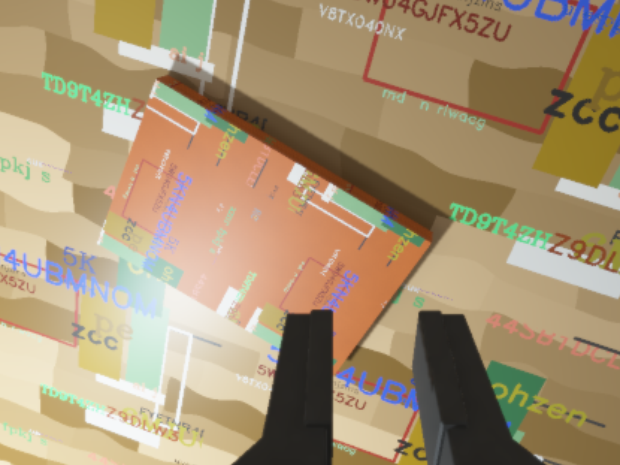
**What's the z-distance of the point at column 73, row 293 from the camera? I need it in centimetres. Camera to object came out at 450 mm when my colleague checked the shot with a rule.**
45 centimetres

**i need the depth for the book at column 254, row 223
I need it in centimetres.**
36.2 centimetres

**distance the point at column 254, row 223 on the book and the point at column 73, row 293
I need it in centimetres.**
19 centimetres

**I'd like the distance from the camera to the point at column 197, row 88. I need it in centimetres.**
34.8 centimetres

